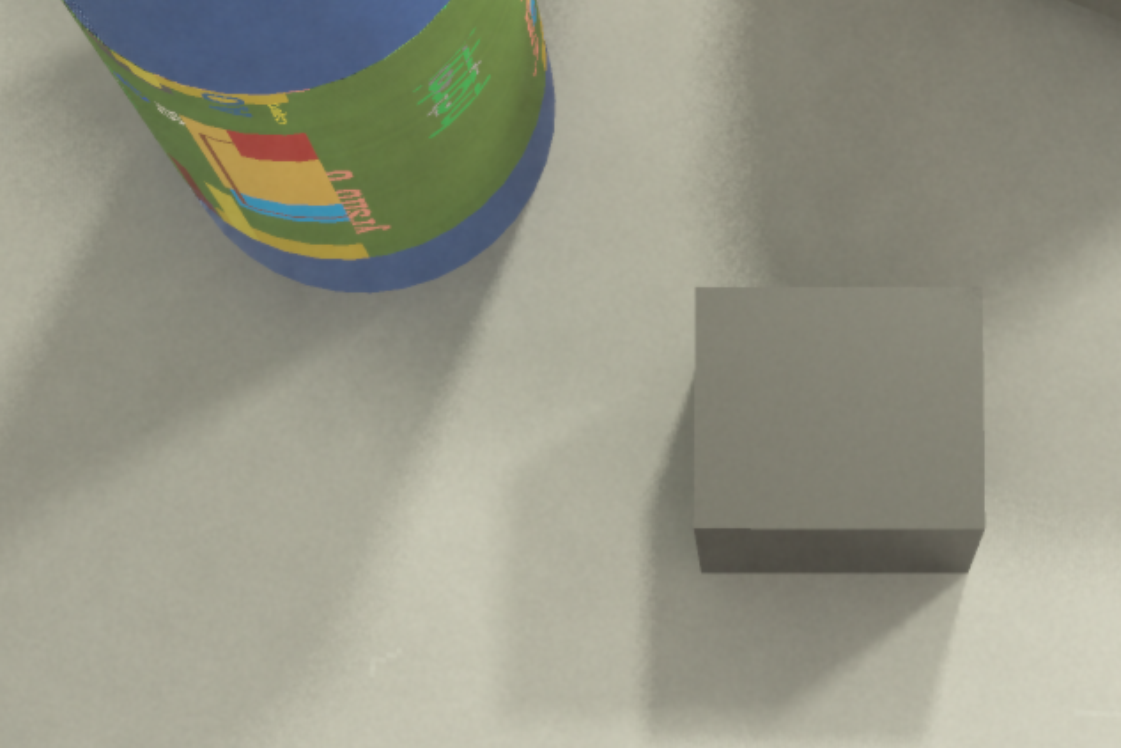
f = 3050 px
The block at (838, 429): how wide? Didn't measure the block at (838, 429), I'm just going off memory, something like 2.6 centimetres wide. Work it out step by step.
Depth ≈ 31.1 cm
Endpoints: (695, 429), (983, 429)
Apparent span = 983 − 695 = 288 px
Physical span = depth × apparent span ÷ focal length = 31.1 × 288 ÷ 3050 = 2.9 cm
